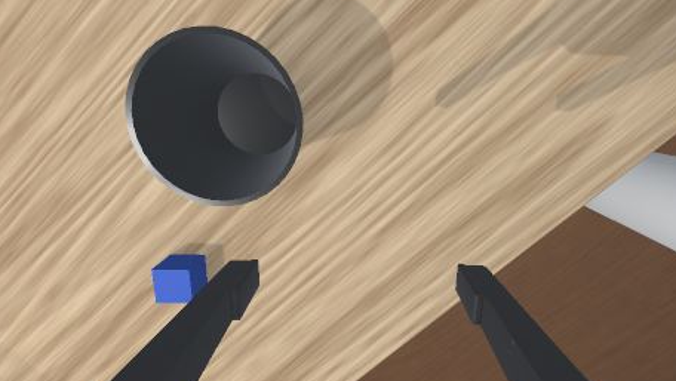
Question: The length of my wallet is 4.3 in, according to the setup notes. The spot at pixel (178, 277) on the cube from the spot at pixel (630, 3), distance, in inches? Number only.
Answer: 13.5

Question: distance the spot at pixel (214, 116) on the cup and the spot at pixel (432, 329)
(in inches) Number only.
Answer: 49.7

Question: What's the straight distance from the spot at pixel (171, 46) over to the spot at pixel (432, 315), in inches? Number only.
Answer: 9.7

